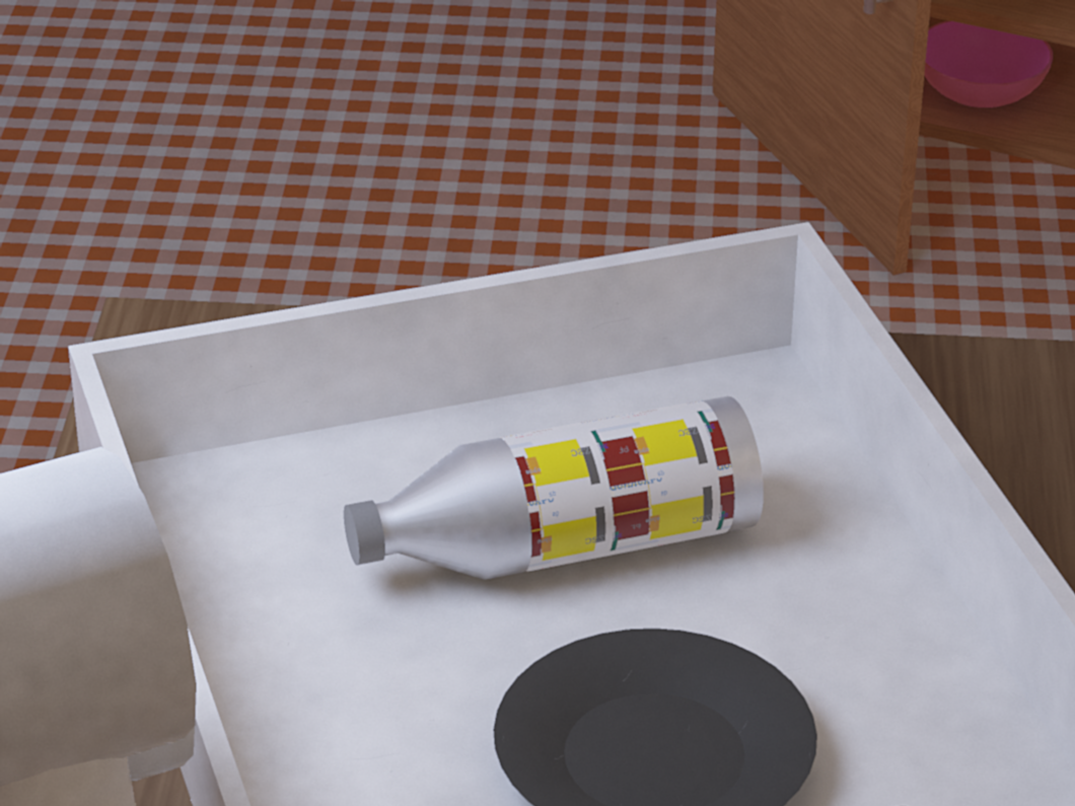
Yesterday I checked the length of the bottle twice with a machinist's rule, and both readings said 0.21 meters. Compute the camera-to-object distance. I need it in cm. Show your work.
Actual span ~ 21.0 cm, as given
Edge pixels: (345, 536), (759, 457)
Span in pixels = sqrt((759 - 345)**2 + (536 - 457)**2) = 421 px
Focal length ~ 3080 px
Depth = focal length * actual span / span in pixels = 3080 * 21.0 / 421 = 153.6 cm
